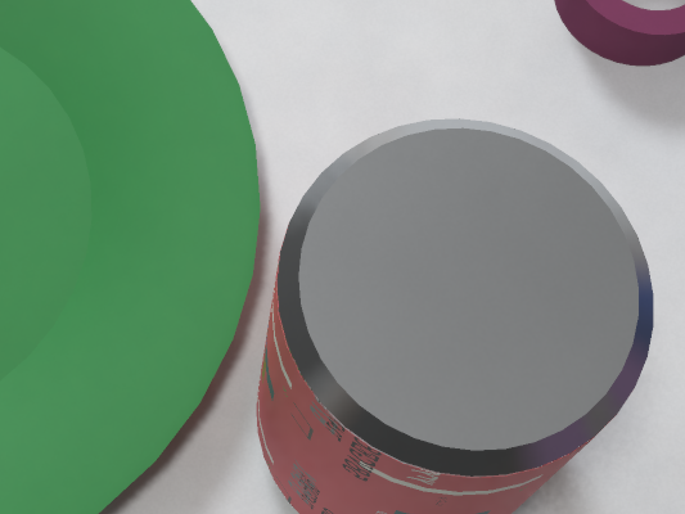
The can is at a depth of 0.287 m.
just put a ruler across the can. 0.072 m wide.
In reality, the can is 0.072 m wide.
